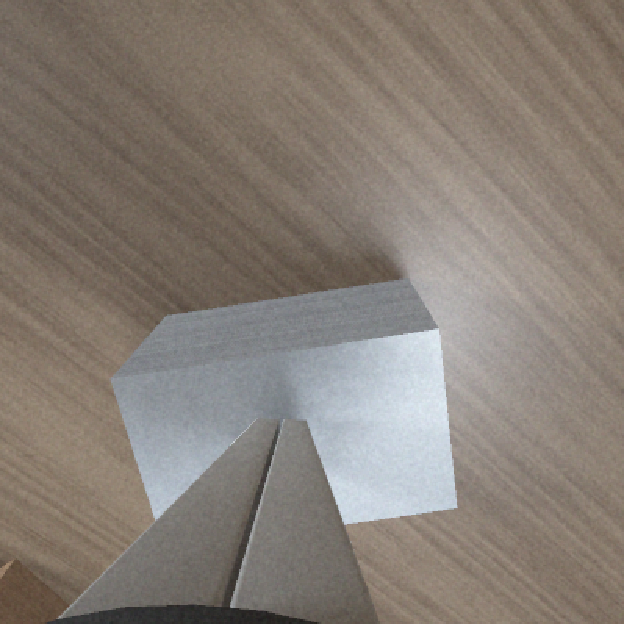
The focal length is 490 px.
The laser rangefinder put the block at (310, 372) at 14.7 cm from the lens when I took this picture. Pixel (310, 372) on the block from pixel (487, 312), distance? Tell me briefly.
It comes to 8.9 cm.

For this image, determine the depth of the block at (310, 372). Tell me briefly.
It's 14.7 cm away.

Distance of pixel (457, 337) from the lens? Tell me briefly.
20 cm.

